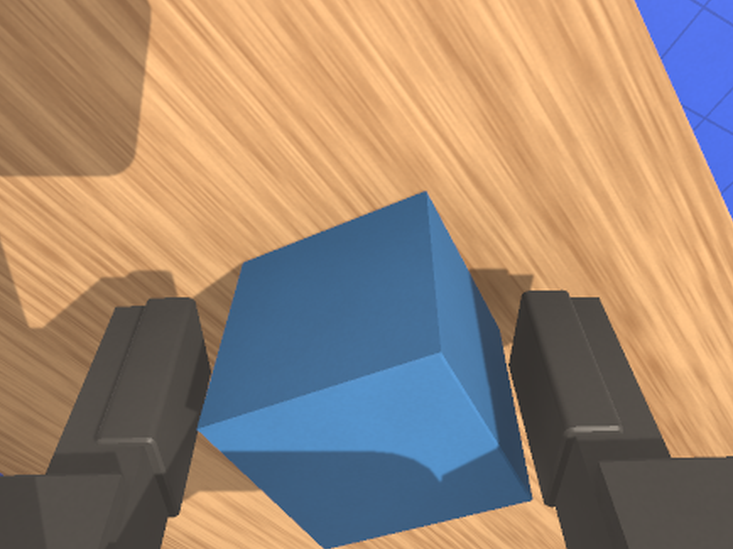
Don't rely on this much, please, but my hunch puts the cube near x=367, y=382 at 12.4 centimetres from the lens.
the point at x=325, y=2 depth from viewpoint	10.7 centimetres.
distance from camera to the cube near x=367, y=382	10.2 centimetres.
